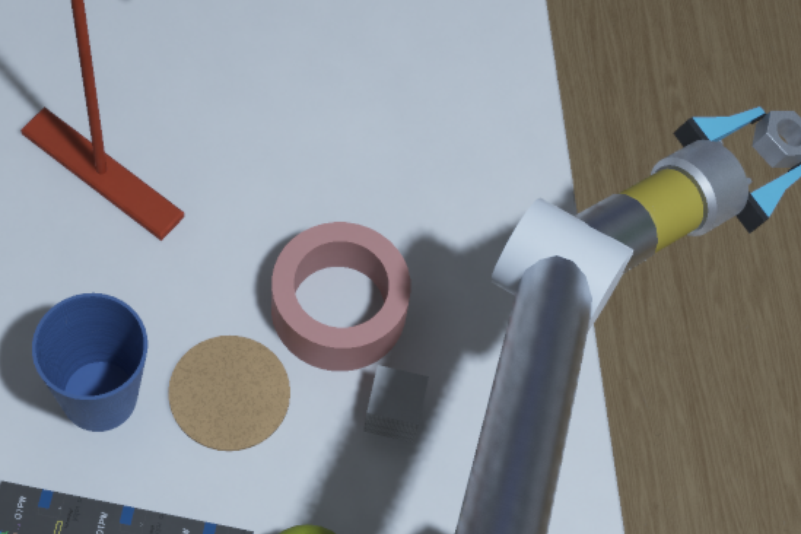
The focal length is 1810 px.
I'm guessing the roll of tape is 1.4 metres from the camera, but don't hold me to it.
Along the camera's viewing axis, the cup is 1.4 metres out.
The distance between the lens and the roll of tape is 1.5 metres.
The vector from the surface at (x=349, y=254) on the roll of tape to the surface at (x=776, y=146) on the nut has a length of 0.4 metres.
